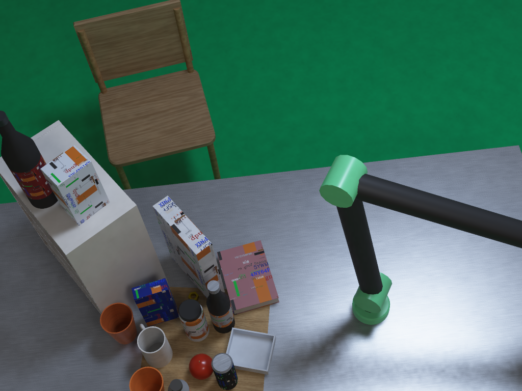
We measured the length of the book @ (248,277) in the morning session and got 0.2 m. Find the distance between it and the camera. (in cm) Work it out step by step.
Actual size = 20.0 cm (given)
Opposite edges: (239, 245), (256, 308)
Size in the image = √((256 - 239)² + (308 - 245)²) = 65 px
Focal length ≈ 730 px
Depth = focal length × actual size / size in the image = 730 × 20.0 / 65 = 224.6 cm
